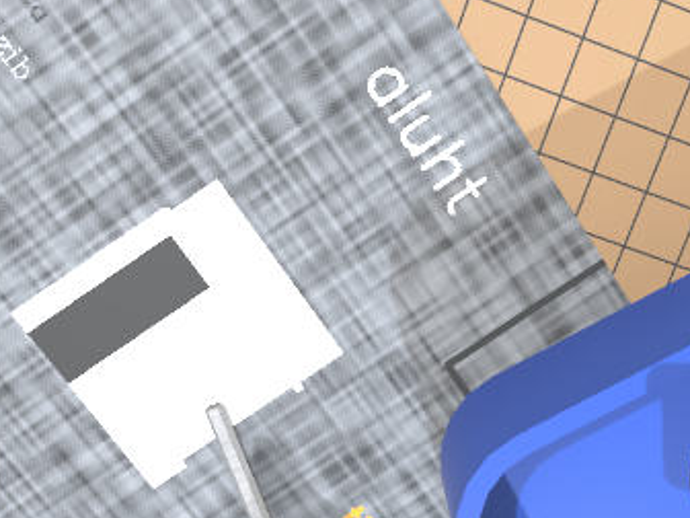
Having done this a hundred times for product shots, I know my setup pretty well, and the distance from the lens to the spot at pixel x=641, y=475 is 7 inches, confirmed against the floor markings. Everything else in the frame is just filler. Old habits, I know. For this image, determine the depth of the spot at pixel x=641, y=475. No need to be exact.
7 inches

